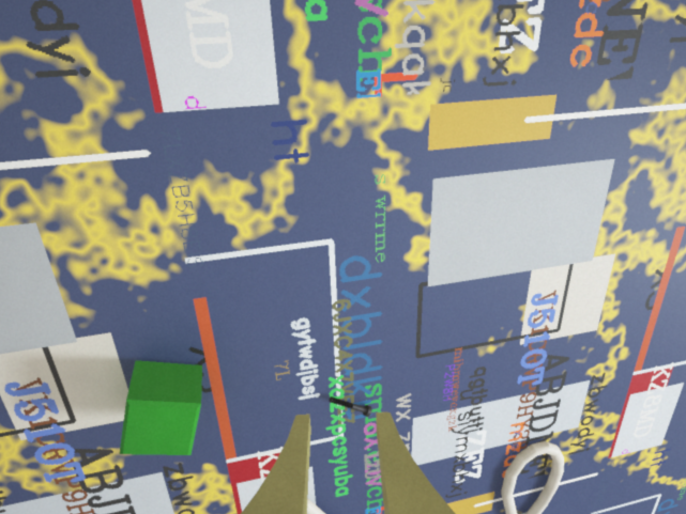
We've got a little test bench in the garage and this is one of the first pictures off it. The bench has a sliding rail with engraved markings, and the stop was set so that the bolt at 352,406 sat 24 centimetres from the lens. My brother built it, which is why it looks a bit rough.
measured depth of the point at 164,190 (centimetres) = 17.8
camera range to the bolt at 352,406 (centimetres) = 24
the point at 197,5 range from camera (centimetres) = 15.6
